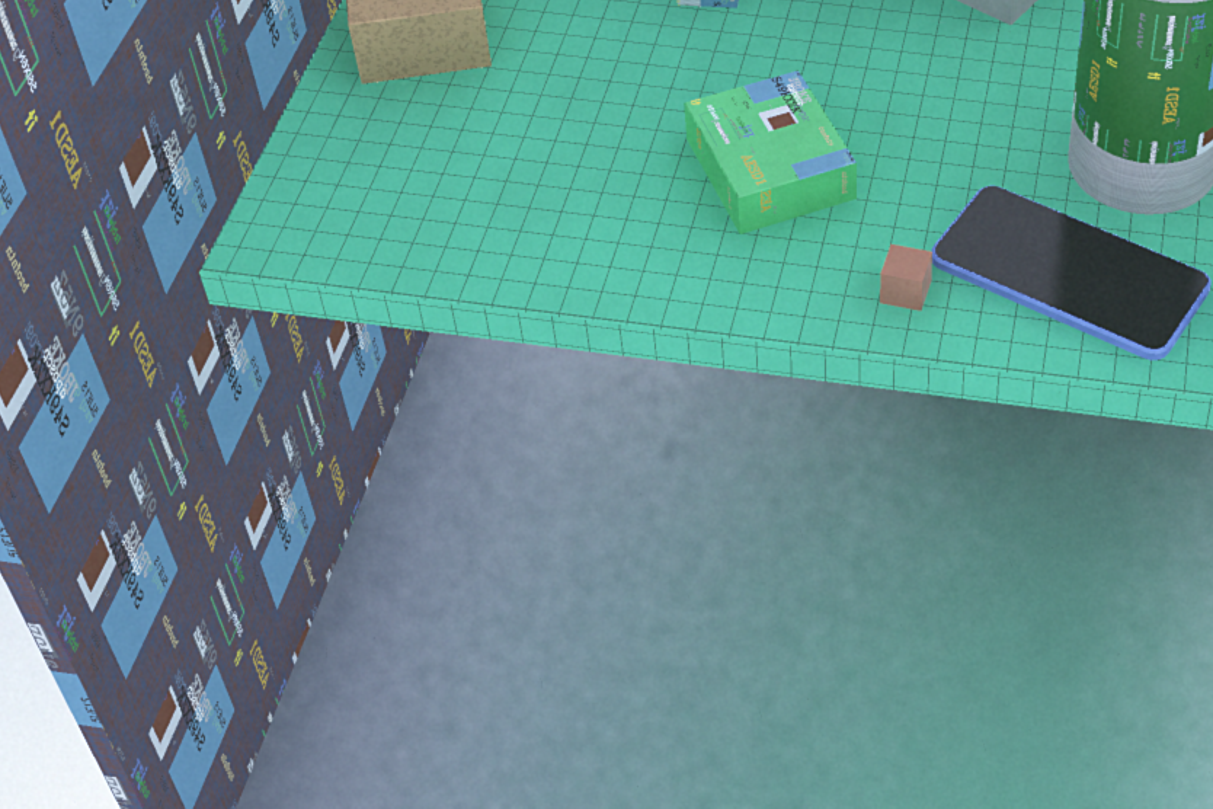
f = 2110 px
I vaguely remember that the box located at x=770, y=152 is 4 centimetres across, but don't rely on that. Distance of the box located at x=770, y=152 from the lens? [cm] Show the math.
Actual span ≈ 7.8 cm
Endpoints: (704, 171), (835, 131)
Span in the image = √((835 - 704)² + (171 - 131)²) = 137 px
Distance from the camera = focal length · actual span / span in the image = 2110 · 7.8 / 137 = 120.1 cm
